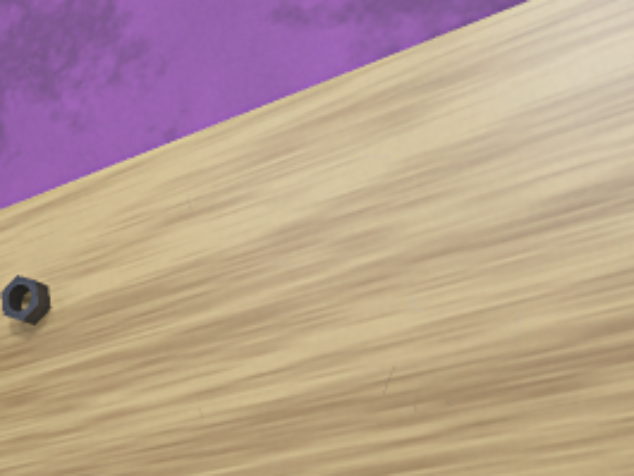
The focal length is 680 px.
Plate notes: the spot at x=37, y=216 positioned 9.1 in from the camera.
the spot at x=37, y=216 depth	9.1 in
